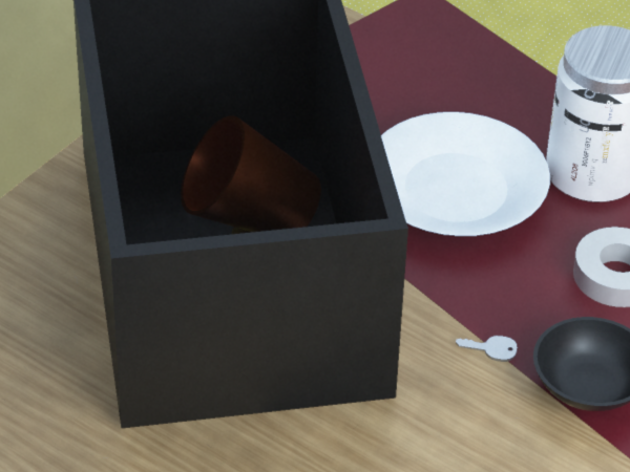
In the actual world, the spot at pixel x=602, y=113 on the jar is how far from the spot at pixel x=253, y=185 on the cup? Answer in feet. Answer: 0.9
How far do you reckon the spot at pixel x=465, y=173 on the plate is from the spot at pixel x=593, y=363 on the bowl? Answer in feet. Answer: 0.7
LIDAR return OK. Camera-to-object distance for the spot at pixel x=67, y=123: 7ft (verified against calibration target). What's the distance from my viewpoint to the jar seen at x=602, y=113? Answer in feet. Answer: 5.4
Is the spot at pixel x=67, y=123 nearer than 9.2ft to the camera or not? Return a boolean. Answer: true
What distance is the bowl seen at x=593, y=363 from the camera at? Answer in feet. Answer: 5.2
